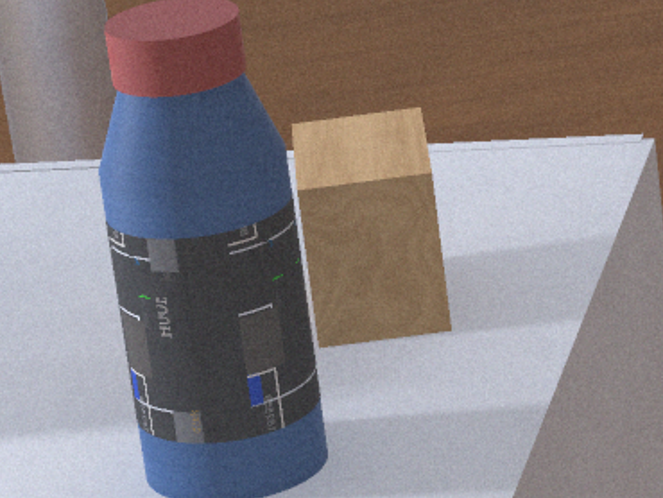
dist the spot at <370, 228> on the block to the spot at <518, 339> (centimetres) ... 4
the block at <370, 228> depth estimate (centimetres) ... 99
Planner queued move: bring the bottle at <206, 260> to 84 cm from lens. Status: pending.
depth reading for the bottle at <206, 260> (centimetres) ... 90
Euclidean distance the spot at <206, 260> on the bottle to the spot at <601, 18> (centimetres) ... 218
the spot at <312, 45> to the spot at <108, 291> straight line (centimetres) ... 204
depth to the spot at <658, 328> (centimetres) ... 110
